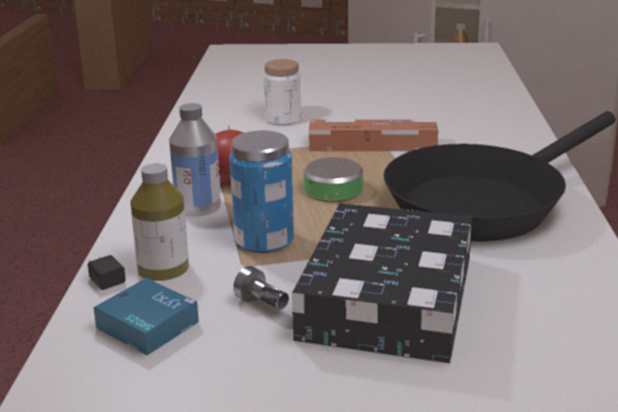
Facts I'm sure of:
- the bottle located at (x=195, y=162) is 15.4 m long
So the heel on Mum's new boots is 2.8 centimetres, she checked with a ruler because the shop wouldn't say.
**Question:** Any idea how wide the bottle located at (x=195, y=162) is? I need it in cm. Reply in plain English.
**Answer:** Around 6.3 centimetres, I'd say.

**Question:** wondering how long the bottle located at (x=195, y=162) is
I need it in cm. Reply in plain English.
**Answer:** Roughly 15.4 centimetres. The 15.4 m figure must have the wrong number or unit.

